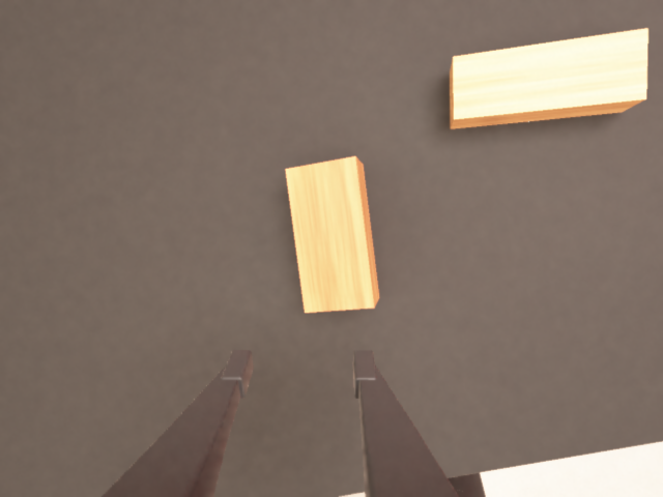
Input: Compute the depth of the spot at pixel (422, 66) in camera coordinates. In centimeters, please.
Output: 23
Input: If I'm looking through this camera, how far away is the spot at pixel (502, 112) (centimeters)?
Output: 20
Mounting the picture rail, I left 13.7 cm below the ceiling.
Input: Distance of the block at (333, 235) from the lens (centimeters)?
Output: 22.2
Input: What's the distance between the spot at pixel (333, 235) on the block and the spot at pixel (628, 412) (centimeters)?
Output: 21.5
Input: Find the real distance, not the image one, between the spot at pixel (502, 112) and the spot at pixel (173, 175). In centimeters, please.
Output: 24.2
